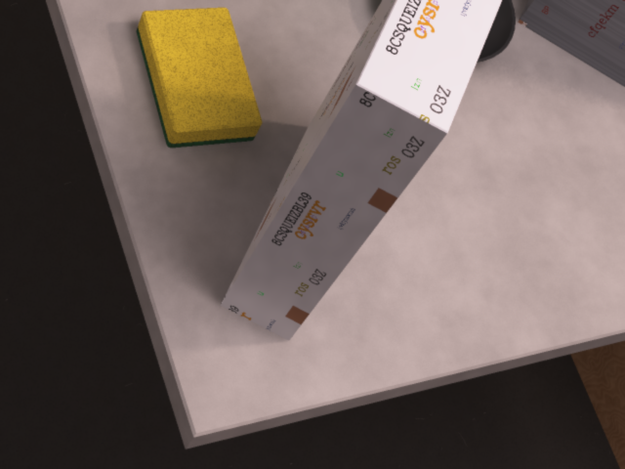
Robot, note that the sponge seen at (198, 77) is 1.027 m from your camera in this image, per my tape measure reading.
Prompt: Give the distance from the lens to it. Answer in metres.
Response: 1.027 m.

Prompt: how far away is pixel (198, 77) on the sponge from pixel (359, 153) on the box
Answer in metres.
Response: 0.293 m.

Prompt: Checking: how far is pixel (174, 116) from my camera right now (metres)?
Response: 1.003 m.

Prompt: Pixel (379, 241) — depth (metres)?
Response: 1.042 m.

